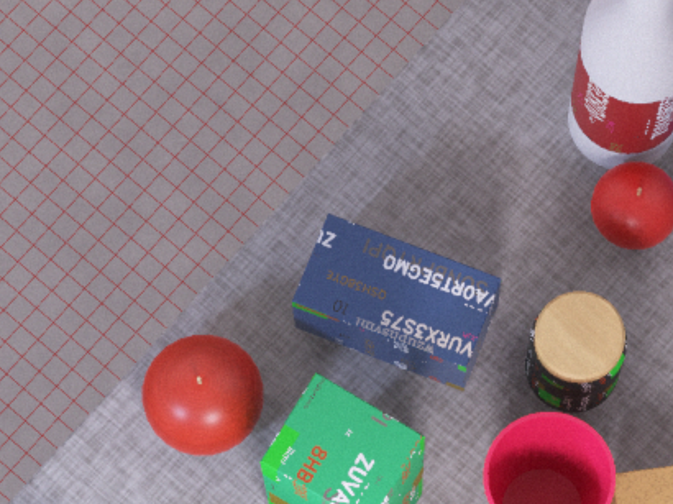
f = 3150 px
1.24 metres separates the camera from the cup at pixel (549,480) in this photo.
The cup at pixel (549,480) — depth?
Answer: 1.24 metres
